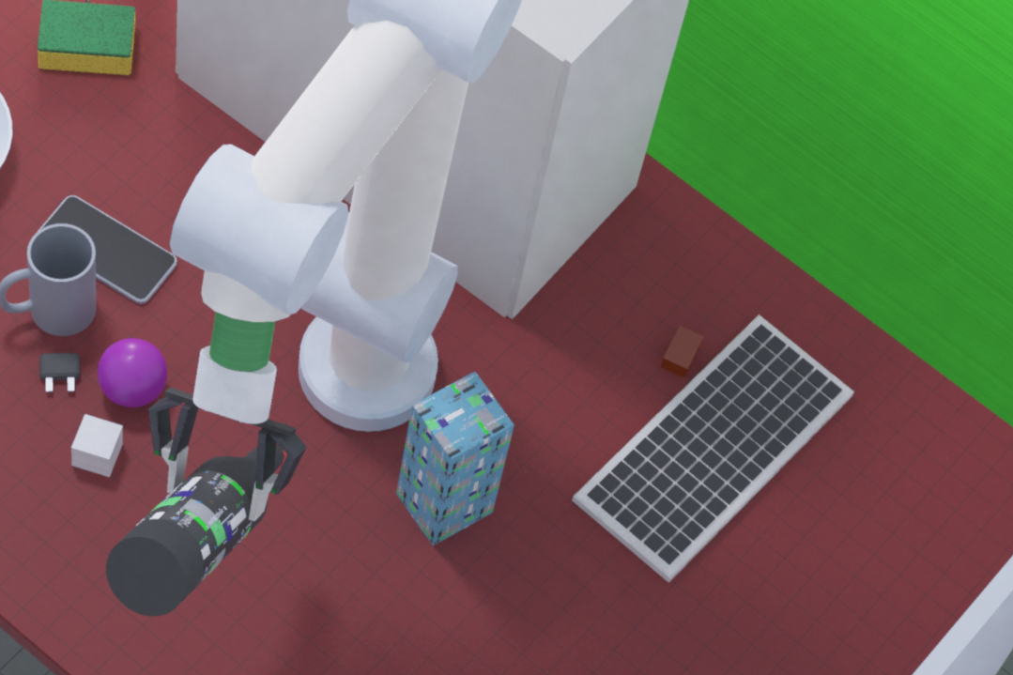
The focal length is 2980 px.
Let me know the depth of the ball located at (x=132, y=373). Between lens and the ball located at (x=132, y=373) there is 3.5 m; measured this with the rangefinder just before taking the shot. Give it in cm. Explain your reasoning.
Distance from the camera = 350.0 cm (from the question)
There's nothing to calculate: the depth is 350.0 cm.
